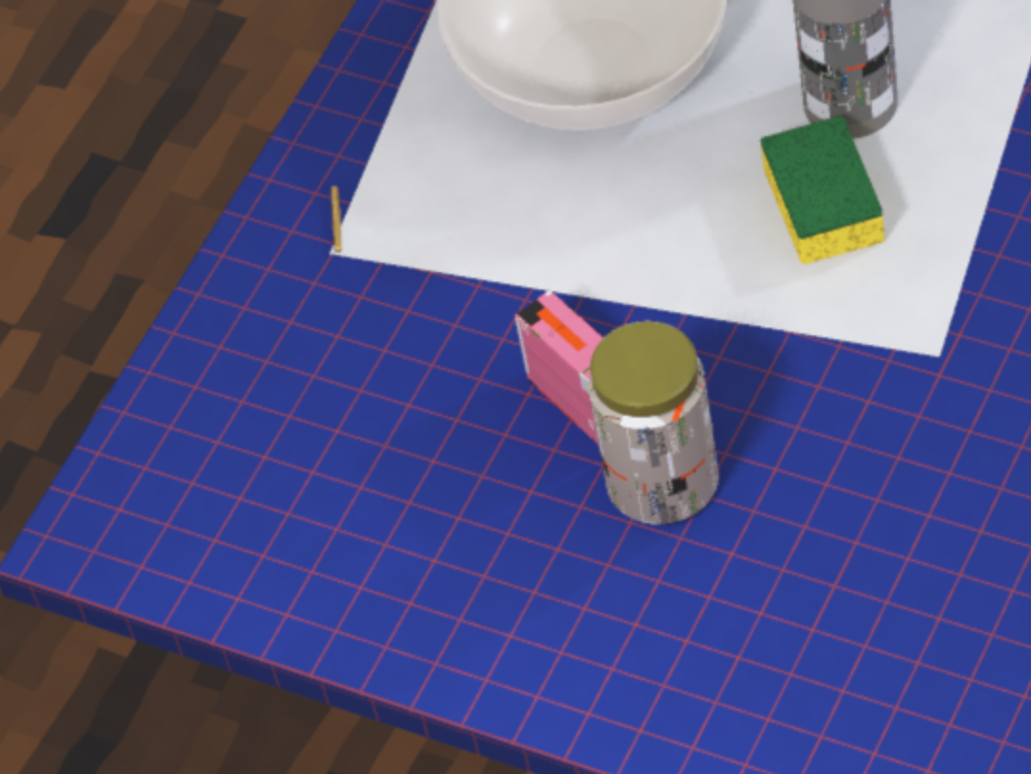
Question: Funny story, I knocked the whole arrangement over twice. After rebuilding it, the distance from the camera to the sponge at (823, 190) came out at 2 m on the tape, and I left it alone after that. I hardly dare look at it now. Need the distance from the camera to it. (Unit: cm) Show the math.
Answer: Distance ≈ 200.0 cm (your figure)
No estimate is needed, so the answer is 200.0 cm.
